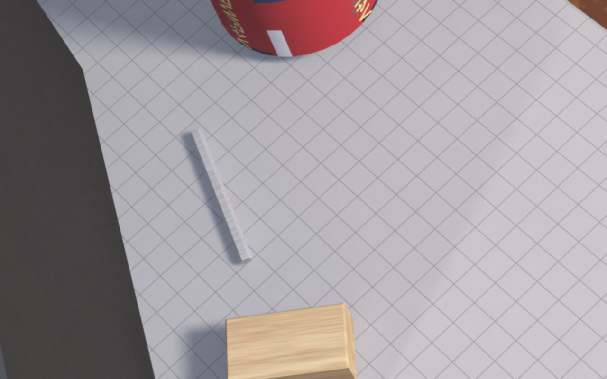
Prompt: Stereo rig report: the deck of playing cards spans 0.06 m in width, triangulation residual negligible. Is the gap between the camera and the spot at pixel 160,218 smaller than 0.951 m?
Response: Yes

